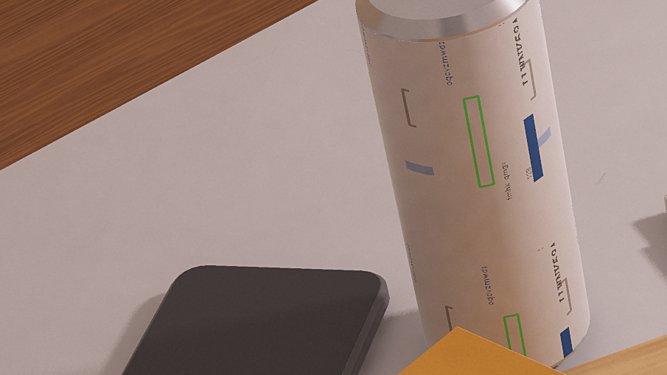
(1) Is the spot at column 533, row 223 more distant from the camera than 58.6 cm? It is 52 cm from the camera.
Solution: nope
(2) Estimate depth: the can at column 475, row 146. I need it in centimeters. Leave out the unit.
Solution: 50.5
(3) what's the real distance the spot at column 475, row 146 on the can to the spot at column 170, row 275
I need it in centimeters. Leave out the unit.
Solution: 12.6
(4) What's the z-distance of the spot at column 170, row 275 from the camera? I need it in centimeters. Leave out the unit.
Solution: 60.5
